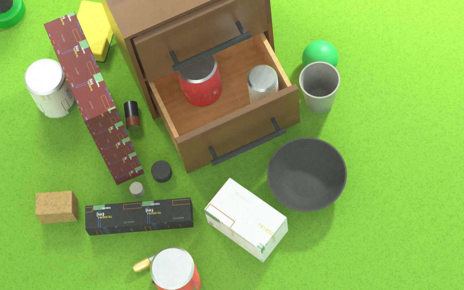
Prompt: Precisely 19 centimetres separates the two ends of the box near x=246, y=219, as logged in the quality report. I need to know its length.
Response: 19 centimetres

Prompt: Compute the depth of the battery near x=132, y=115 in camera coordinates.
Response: About 271 centimetres

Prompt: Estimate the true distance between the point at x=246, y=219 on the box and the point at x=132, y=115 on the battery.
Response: About 43 centimetres

